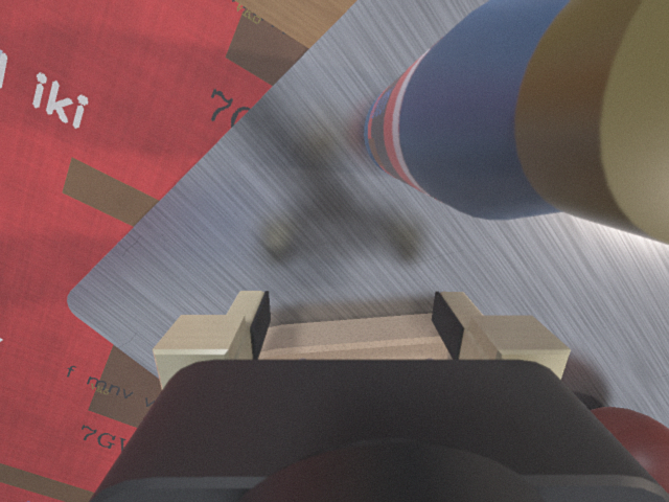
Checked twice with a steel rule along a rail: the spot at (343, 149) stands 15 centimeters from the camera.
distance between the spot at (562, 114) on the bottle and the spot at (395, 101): 6 centimeters
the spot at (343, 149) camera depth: 15 centimeters
